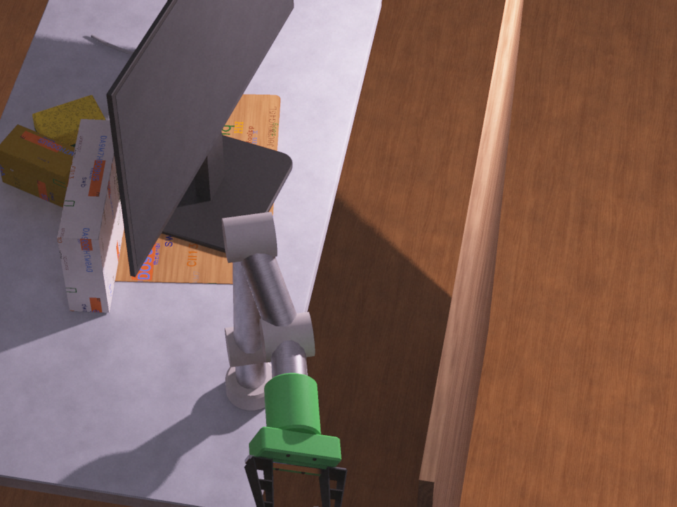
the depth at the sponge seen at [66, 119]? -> approximately 9.9 ft
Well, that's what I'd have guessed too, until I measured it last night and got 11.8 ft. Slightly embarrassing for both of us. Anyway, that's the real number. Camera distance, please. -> 11.8 ft
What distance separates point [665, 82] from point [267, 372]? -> approximately 7.8 ft
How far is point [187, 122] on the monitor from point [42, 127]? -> approximately 1.6 ft
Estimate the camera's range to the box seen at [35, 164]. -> approximately 11.3 ft
